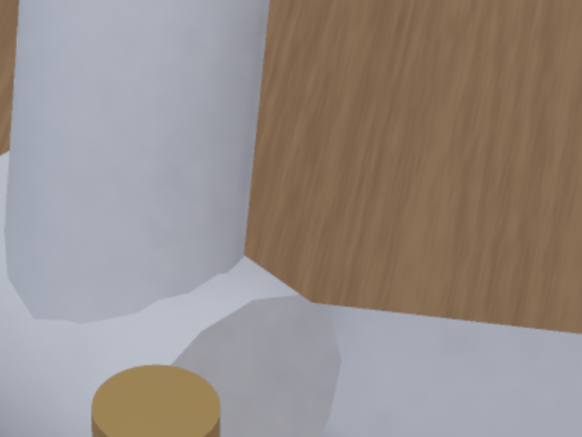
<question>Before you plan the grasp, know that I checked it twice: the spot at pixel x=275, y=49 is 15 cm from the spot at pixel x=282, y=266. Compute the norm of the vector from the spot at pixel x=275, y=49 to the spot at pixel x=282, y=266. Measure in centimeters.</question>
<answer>15 cm</answer>
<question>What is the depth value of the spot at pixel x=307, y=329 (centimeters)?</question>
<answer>98 cm</answer>
